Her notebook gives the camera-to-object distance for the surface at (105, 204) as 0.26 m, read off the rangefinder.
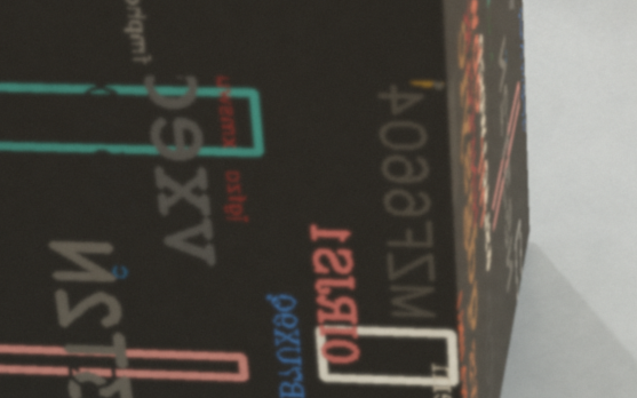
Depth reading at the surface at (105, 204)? 0.26 m.
